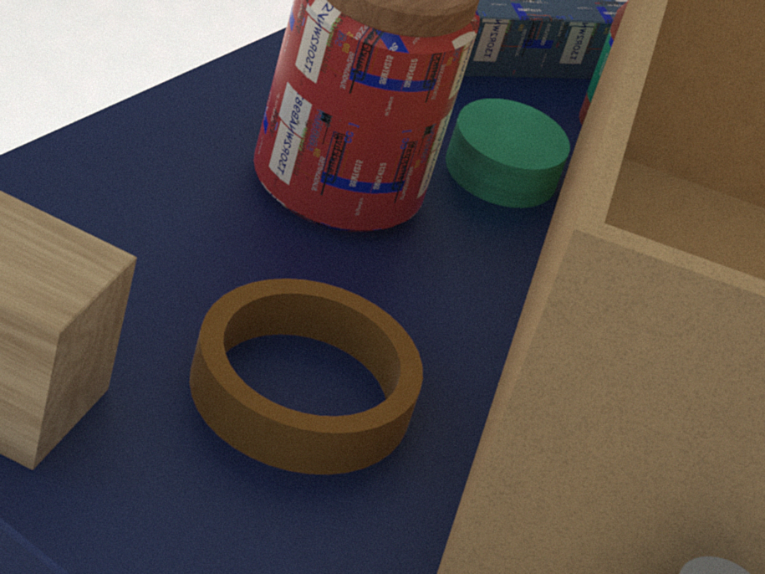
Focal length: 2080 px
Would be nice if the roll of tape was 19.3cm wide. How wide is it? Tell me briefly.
Maybe 9.3cm.
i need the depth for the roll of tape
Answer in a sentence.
The roll of tape sits about 83.8cm away.
